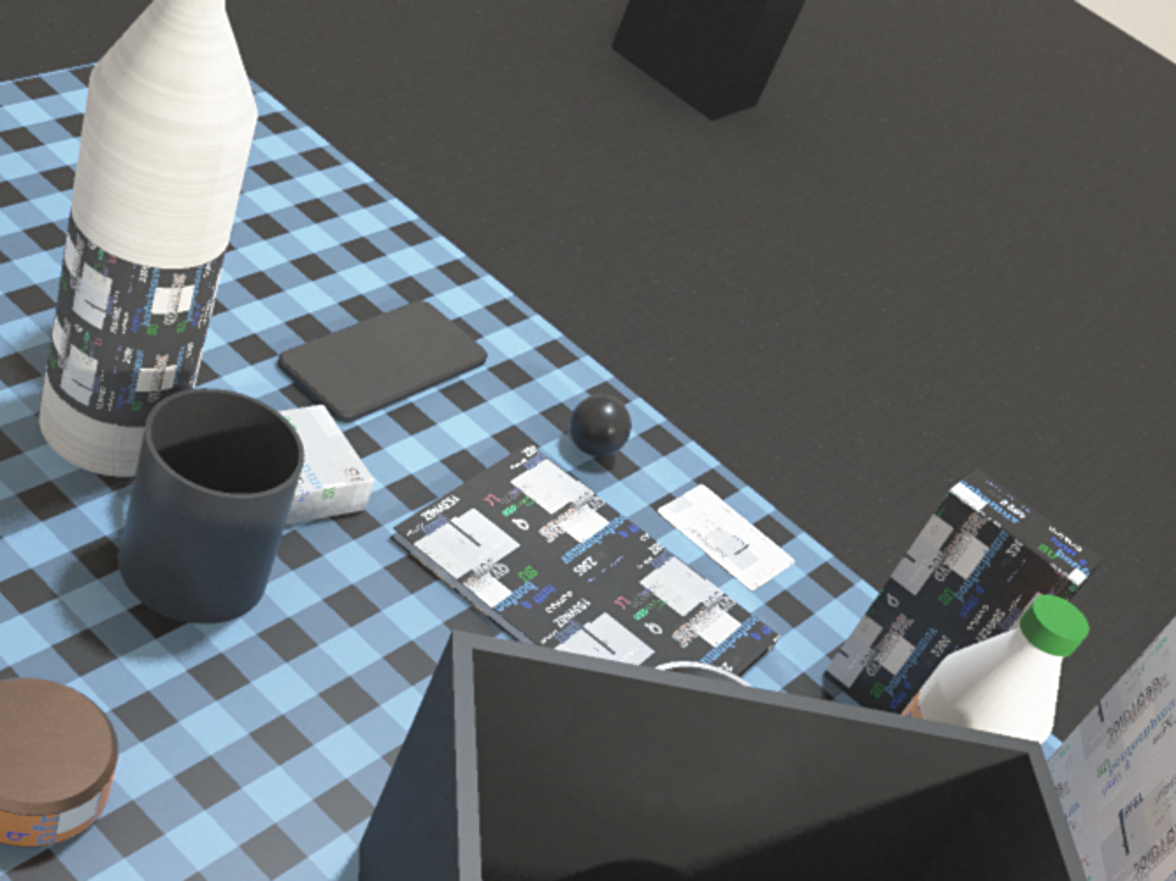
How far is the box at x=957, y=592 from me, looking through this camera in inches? approximately 37.9 inches
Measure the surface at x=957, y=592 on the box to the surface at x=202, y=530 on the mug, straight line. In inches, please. approximately 17.3 inches
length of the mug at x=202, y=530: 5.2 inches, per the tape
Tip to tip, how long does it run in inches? 5.2 inches
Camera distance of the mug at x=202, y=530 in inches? approximately 34.6 inches
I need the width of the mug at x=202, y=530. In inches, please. approximately 3.3 inches
